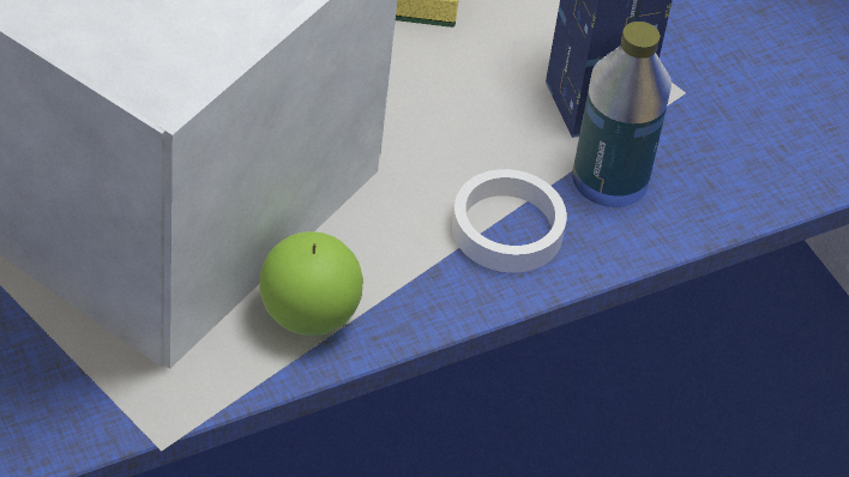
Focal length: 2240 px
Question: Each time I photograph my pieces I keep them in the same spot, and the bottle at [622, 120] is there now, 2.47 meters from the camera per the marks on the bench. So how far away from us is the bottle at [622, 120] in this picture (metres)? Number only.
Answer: 2.47

